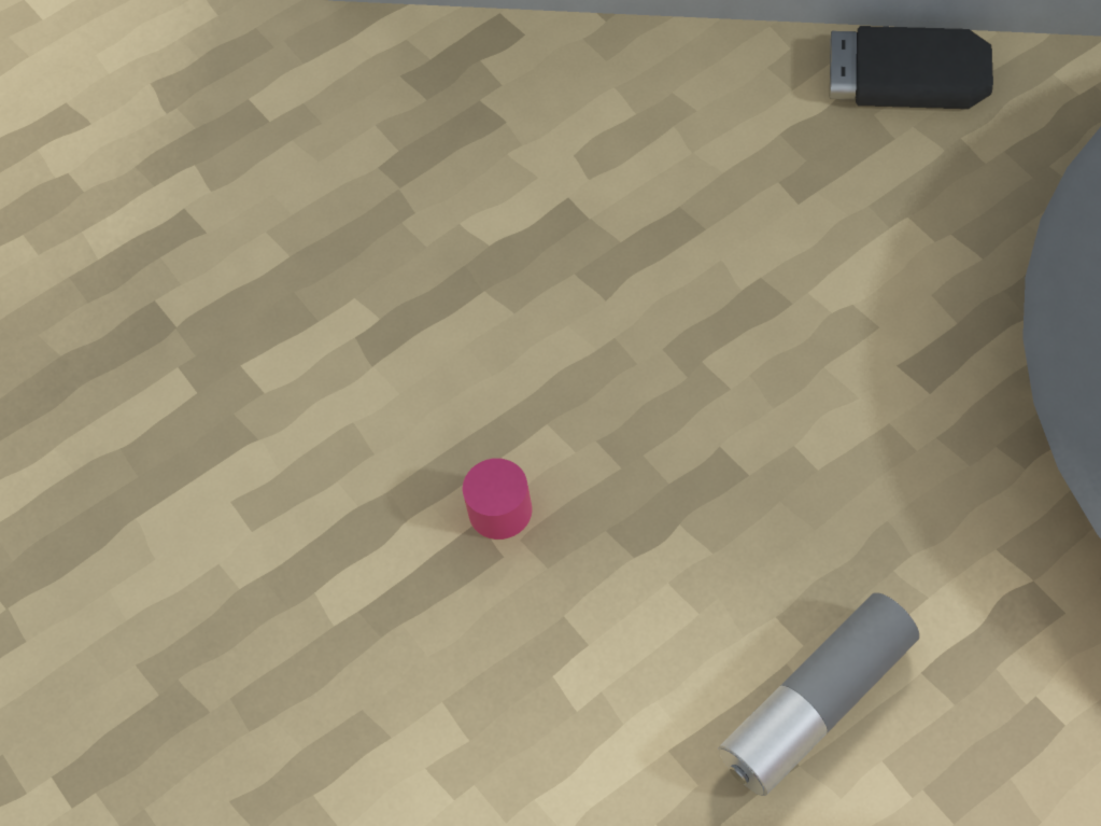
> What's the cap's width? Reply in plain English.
I'd say 15 millimetres.
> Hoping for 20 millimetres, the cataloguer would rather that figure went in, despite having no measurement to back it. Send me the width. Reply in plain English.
Roughly 15 millimetres.
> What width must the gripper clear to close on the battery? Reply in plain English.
14 millimetres, roughly.
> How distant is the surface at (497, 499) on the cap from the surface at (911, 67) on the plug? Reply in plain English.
Roughly 166 millimetres in a straight line.
